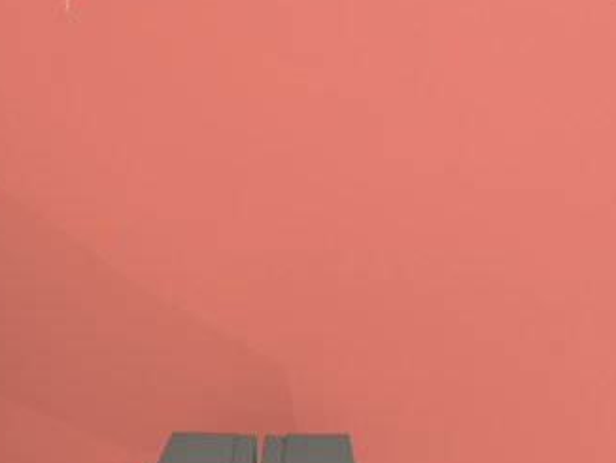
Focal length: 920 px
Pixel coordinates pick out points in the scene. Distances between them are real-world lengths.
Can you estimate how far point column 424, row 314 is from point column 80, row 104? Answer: approximately 51 mm
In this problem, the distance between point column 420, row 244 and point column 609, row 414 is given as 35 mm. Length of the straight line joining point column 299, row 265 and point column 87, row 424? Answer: approximately 36 mm
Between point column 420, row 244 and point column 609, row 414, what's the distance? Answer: 35 mm
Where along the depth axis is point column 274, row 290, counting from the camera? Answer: approximately 119 mm
